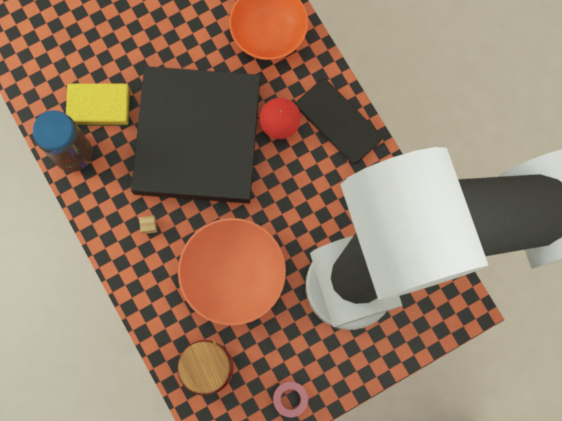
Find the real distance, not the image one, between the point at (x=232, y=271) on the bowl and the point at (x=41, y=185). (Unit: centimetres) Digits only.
94.9

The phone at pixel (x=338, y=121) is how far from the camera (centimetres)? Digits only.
142.7

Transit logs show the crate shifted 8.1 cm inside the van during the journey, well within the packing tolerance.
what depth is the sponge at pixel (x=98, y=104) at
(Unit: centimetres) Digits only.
140.3

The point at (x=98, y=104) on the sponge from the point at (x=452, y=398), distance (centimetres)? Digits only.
117

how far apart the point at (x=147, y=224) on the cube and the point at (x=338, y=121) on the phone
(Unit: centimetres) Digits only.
36.2

